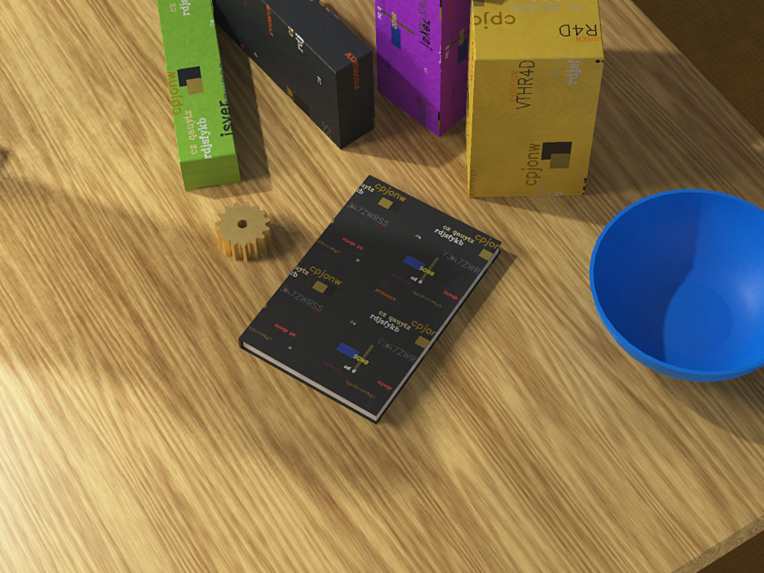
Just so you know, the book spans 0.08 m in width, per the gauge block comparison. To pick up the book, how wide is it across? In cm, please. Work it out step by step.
Physical size = 8.0 cm (from the question)
Answer: 8.0 cm
